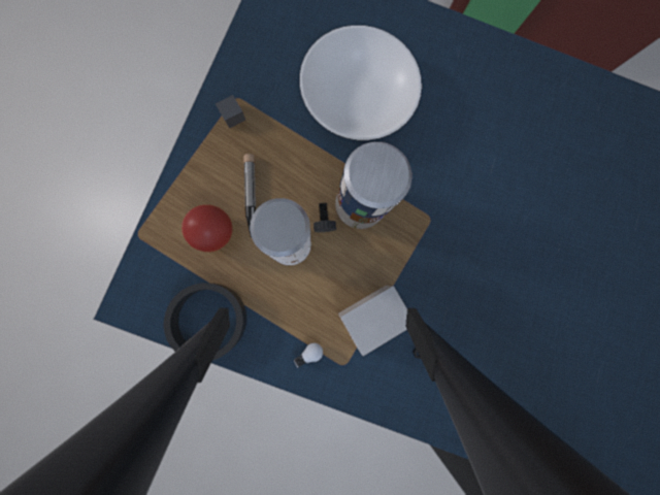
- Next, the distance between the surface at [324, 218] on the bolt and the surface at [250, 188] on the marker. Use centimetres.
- About 10.2 cm
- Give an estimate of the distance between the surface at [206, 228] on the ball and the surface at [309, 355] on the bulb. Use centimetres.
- About 18.9 cm
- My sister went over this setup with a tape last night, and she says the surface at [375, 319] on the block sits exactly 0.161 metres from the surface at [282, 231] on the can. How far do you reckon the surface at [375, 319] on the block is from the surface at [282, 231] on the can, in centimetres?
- 16.1 cm
